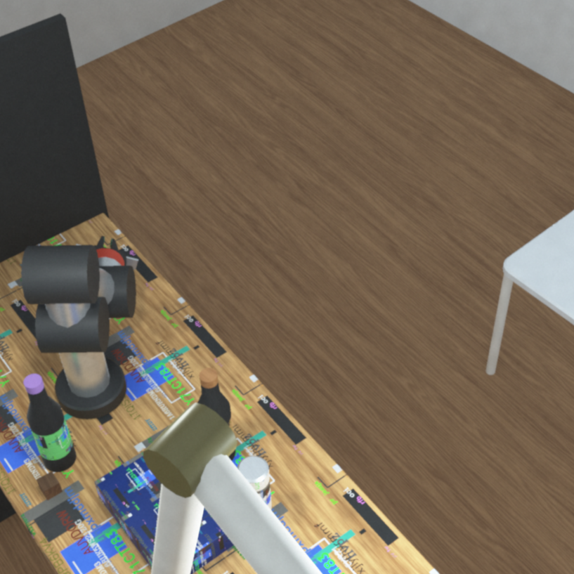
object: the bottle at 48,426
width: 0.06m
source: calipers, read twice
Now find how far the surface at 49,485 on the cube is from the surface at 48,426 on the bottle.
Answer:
I get 0.12m.
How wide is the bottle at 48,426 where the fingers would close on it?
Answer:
0.06m wide.
